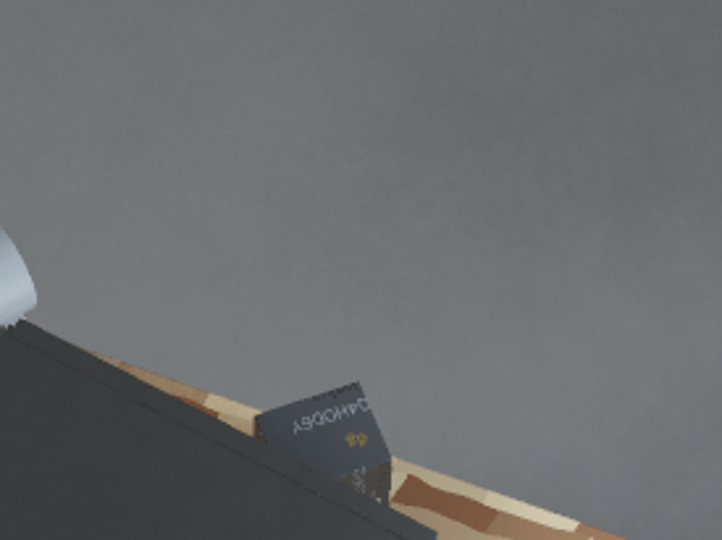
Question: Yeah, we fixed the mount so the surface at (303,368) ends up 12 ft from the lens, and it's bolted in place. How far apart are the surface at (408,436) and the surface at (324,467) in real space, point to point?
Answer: approx. 3.4 ft

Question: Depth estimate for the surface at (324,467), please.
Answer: approx. 8.5 ft

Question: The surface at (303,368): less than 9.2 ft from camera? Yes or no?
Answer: no

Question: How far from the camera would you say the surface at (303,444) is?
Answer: approx. 8.5 ft

